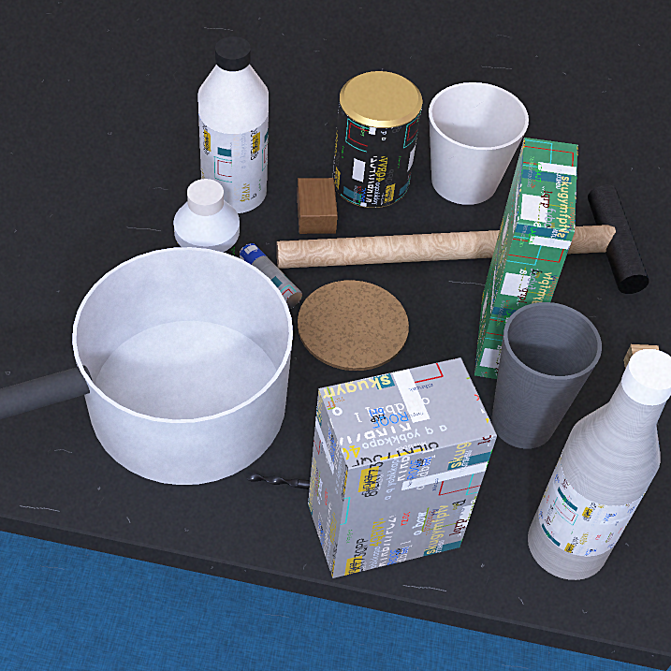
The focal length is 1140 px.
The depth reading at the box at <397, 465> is 73.7 cm.
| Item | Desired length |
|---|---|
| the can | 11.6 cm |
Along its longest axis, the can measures 12.5 cm.
